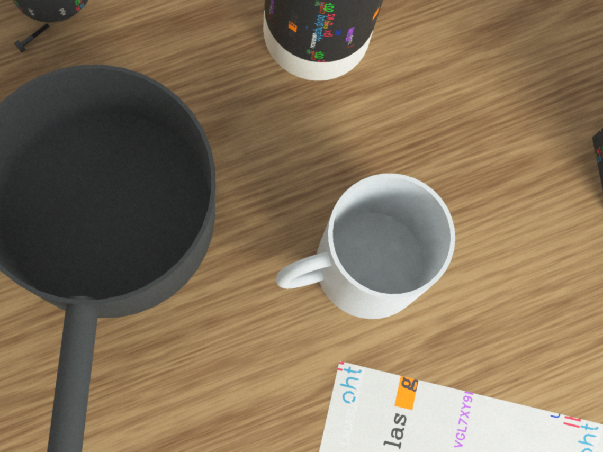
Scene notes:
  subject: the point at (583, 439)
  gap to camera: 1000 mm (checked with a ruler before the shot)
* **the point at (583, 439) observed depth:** 1000 mm.
